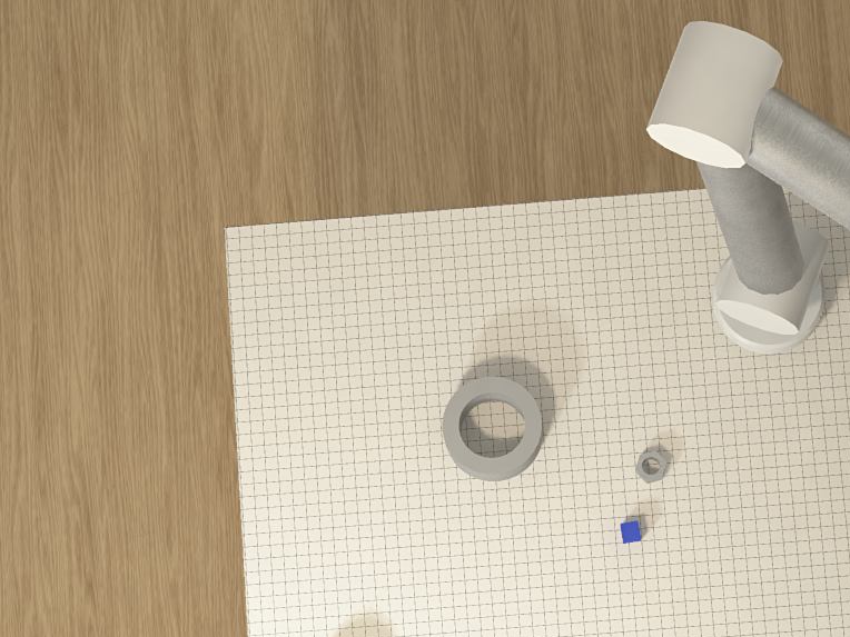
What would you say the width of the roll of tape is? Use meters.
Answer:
0.11
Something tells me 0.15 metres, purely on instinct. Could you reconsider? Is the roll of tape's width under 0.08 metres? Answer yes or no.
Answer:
no
